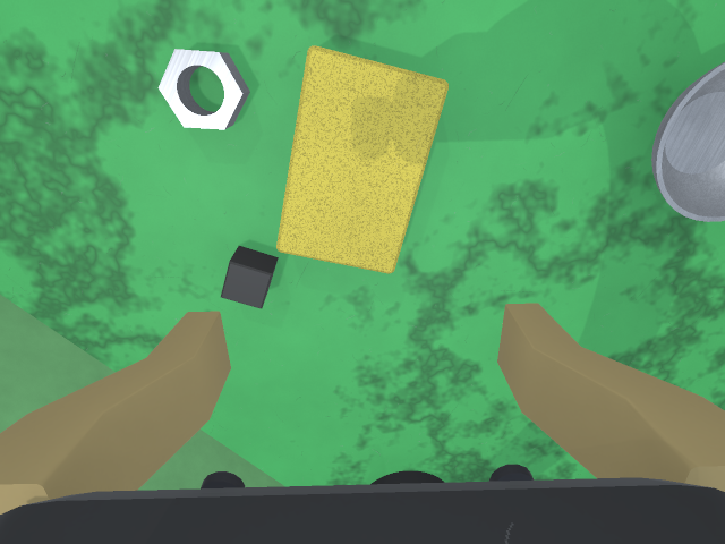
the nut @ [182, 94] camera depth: 234mm
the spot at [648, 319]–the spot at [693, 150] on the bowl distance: 128mm
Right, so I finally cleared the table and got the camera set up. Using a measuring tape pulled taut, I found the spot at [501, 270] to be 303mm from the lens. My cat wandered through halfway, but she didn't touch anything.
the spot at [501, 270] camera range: 303mm
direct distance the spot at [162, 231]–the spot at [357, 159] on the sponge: 144mm
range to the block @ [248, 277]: 268mm
